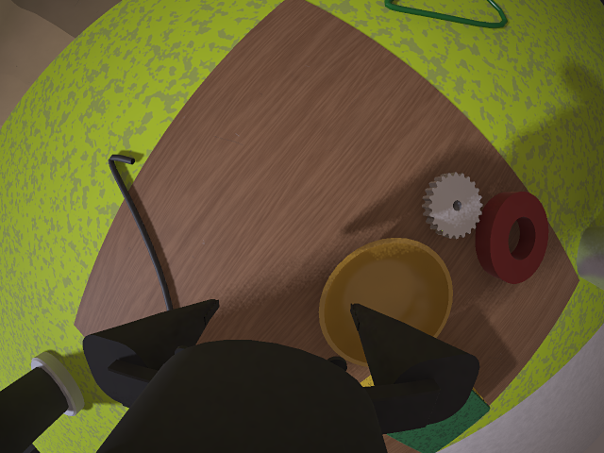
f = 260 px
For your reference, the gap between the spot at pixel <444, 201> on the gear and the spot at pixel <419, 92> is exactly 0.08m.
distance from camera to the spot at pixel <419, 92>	0.16m
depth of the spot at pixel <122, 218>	0.17m
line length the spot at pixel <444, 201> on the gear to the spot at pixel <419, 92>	0.08m
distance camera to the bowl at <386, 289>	0.17m
